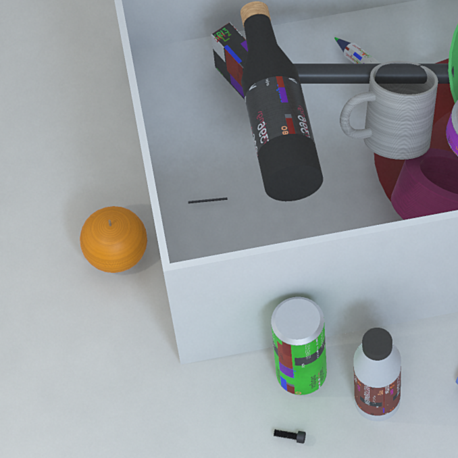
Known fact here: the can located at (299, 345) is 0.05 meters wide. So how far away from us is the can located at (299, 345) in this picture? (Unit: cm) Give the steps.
Real size ≈ 5.0 cm, as given
Edge pixels: (273, 348), (325, 344)
Apparent size = √((325 - 273)² + (348 - 344)²) = 52 px
Focal length ≈ 2290 px
Depth = focal length · real size / apparent size = 2290 · 5.0 / 52 = 220.2 cm
